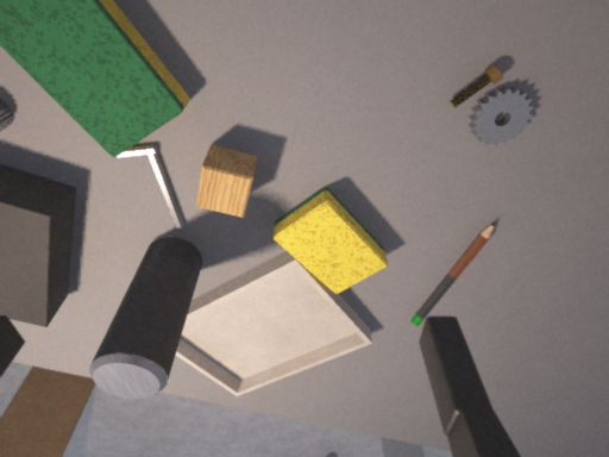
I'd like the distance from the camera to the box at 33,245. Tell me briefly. The depth is 307mm.
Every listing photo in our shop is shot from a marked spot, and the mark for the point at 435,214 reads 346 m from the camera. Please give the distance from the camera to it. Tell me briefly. About 346mm, going by the photo. Is 346 m a typo?
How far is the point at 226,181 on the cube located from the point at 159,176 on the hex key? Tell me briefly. Roughly 69mm.
